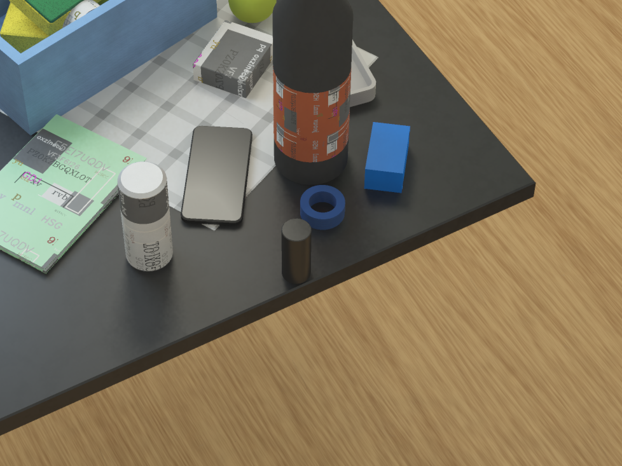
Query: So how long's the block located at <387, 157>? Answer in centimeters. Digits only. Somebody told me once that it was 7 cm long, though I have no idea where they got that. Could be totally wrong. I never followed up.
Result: 8
